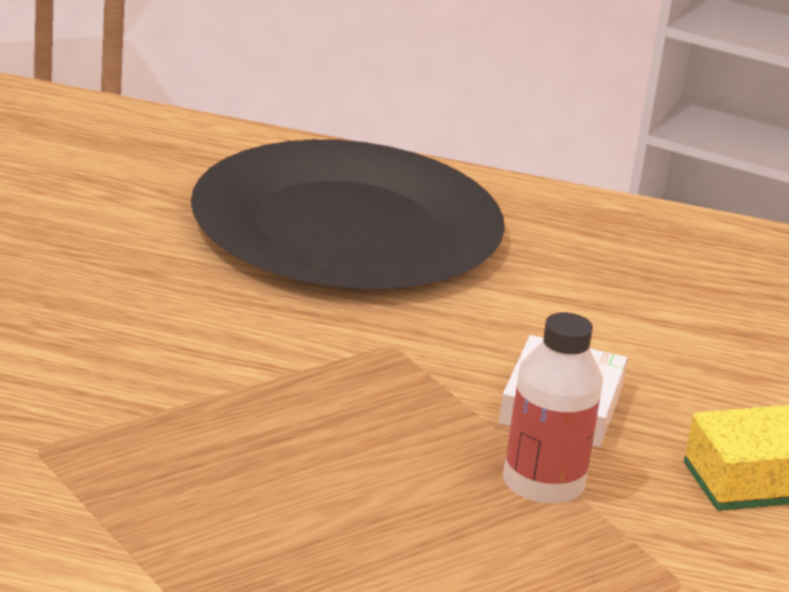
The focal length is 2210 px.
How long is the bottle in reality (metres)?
0.12 meters

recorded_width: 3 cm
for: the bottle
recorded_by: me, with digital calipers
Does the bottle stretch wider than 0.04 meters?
no

